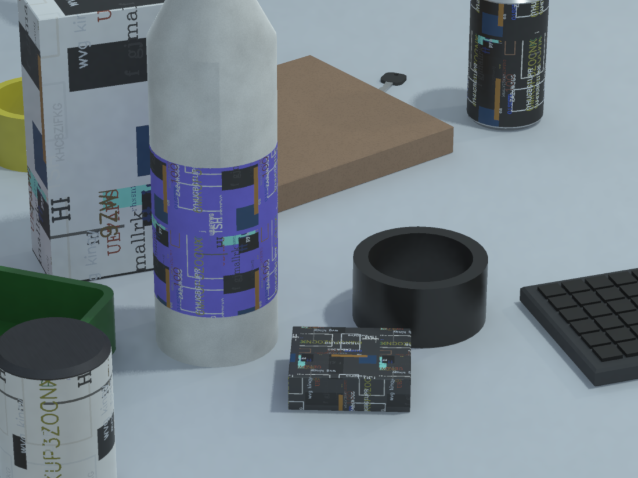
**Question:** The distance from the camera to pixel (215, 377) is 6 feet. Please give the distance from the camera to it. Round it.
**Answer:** 6 feet

